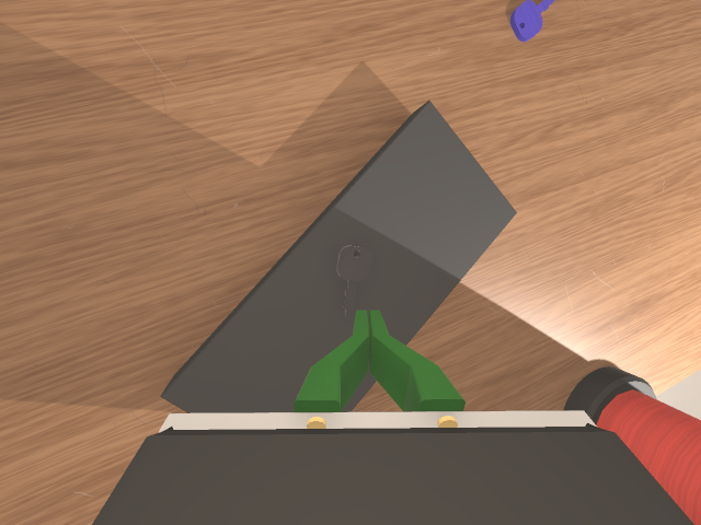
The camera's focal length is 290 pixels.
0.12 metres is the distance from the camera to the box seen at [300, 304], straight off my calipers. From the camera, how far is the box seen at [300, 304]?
0.12 metres
